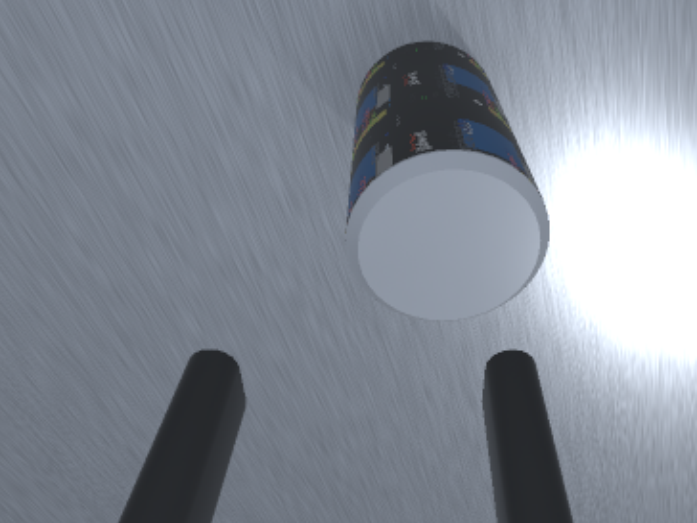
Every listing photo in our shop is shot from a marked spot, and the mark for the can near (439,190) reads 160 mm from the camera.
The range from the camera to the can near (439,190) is 160 mm.
